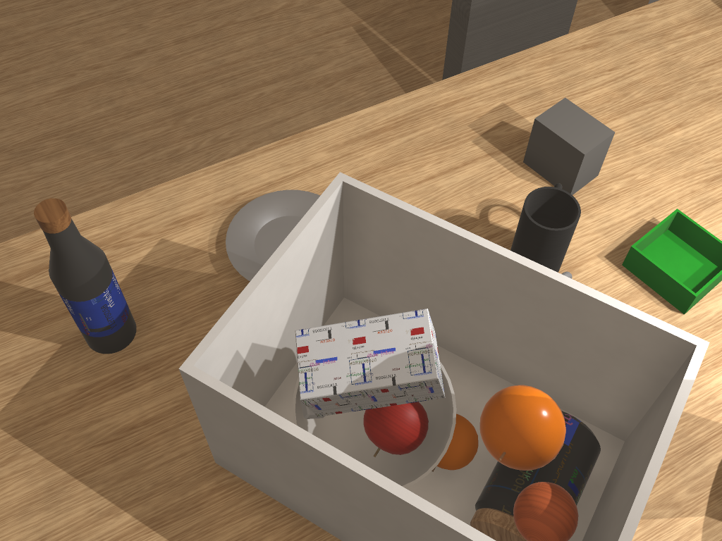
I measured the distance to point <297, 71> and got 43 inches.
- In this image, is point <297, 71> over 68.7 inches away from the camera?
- No.
